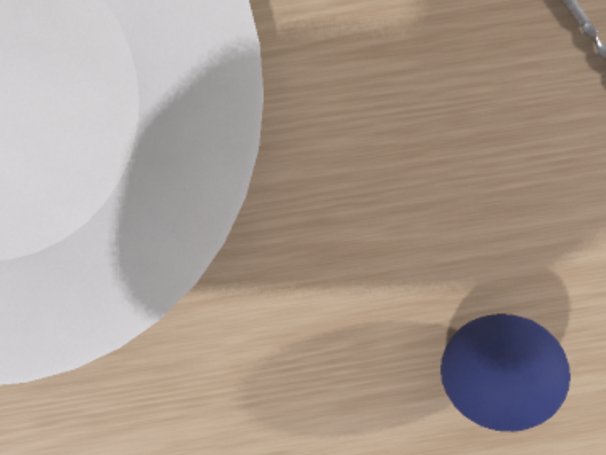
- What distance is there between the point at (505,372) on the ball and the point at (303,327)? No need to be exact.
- roughly 7 cm
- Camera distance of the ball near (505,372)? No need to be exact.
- roughly 20 cm
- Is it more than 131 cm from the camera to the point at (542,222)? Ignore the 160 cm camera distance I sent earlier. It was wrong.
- no
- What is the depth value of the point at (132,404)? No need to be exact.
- roughly 22 cm
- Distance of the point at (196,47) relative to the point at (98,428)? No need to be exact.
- roughly 14 cm
